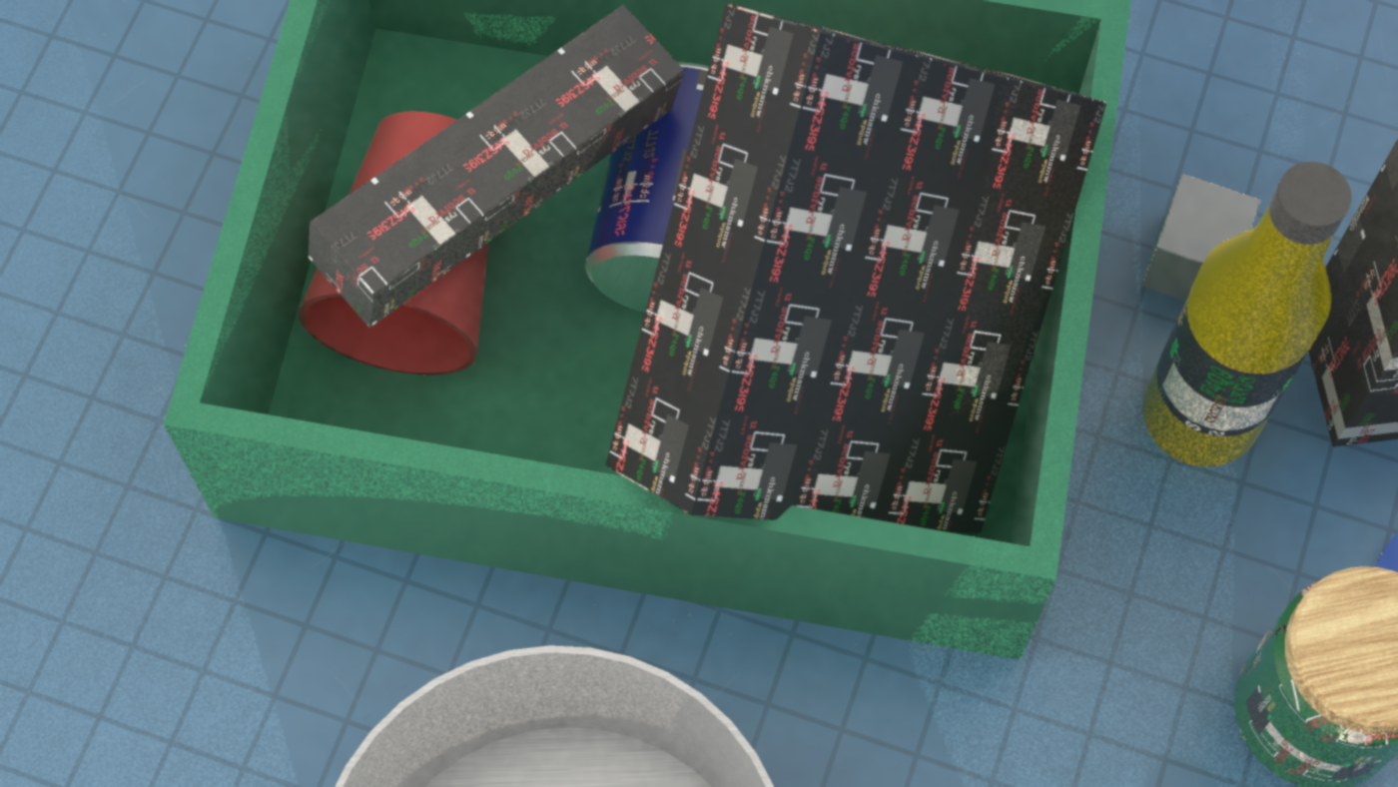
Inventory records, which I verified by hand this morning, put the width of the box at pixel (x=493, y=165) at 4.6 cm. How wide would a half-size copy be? 2.3 cm
